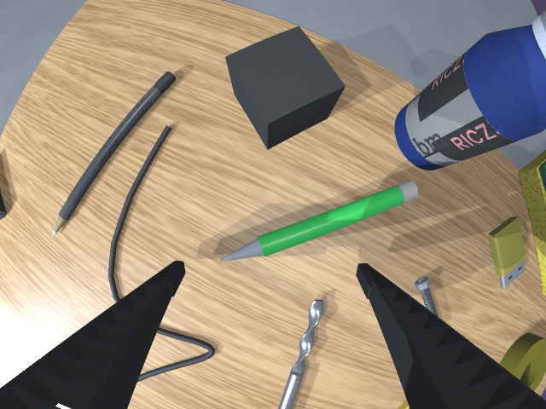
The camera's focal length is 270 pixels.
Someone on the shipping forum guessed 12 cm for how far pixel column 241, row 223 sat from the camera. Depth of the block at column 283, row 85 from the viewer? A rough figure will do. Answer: 11 cm
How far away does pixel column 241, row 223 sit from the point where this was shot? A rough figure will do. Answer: 14 cm
